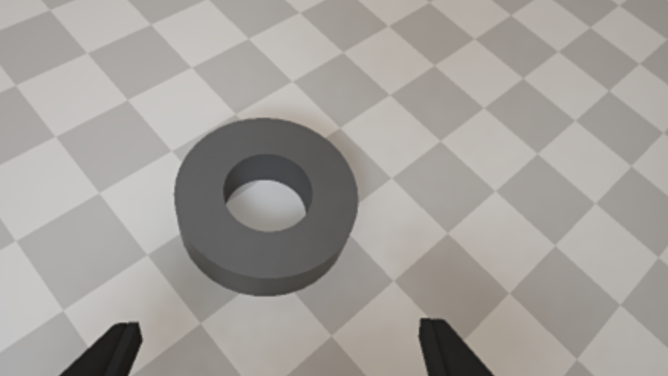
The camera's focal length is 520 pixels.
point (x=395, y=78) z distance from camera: 0.249 m
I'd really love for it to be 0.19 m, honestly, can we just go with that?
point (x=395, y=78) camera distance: 0.249 m
